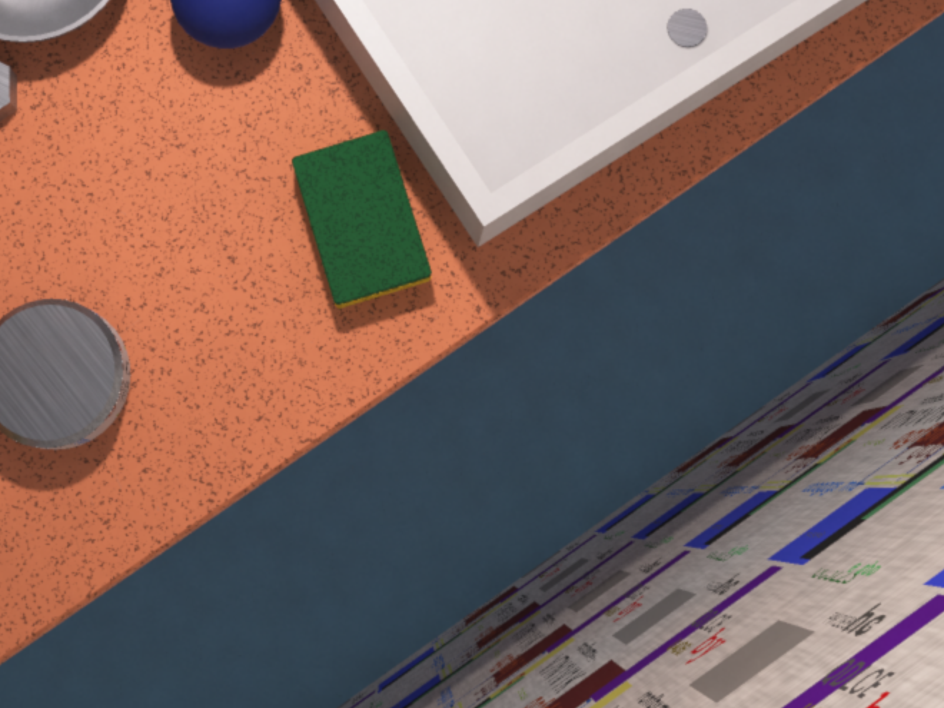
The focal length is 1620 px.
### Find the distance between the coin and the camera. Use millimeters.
980 mm.

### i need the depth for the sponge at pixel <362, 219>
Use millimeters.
944 mm.

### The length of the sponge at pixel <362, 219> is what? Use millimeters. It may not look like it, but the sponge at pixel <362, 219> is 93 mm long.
93 mm.

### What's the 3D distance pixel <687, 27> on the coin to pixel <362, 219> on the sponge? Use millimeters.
231 mm.

